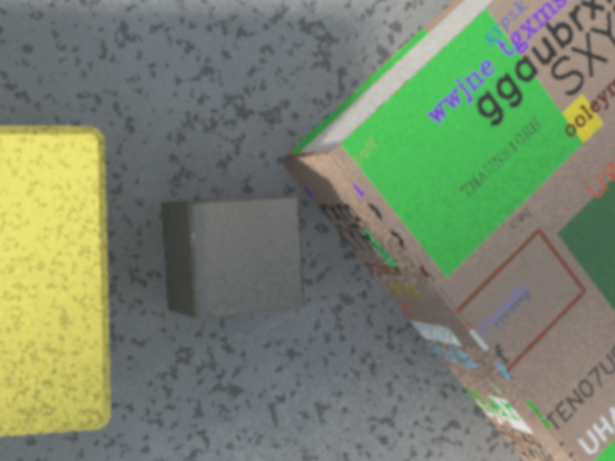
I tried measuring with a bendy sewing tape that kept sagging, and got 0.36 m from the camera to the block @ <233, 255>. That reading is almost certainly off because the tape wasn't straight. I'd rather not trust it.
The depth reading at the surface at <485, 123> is 0.3 m.
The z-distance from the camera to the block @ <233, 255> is 0.28 m.
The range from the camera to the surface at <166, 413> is 0.3 m.
